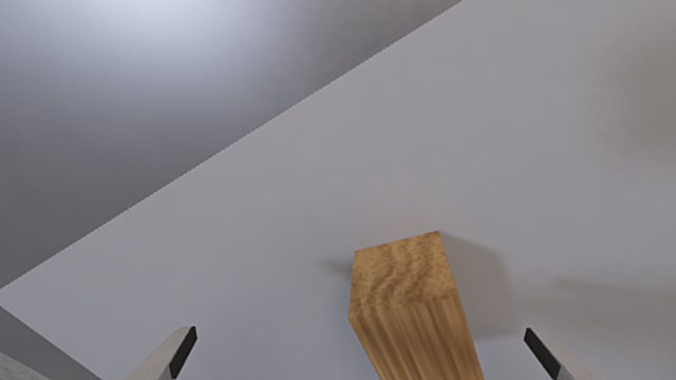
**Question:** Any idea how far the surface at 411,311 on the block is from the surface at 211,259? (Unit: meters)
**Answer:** 0.097

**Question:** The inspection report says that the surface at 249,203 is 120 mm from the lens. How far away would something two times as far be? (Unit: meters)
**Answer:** 0.24

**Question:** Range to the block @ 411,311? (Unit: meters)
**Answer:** 0.091

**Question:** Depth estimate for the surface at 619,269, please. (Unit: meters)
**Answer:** 0.115

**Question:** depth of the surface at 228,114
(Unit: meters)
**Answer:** 0.106

